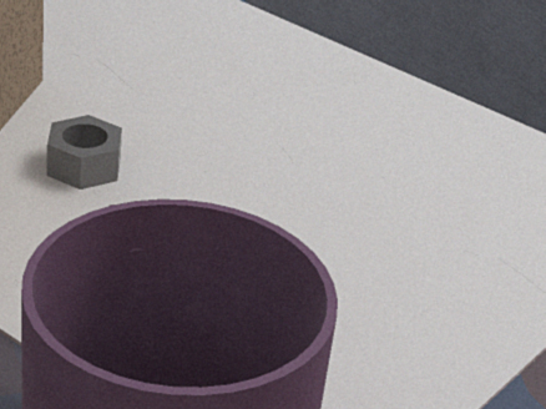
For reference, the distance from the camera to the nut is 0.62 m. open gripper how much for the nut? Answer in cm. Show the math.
Depth = 62.0 cm (as stated)
Edges: (47, 152), (120, 152)
Size in pixels = 120 - 47 = 73 px
Focal length ≈ 1410 px
Physical size = depth × size in pixels / focal length = 62.0 × 73 / 1410 = 3.2 cm
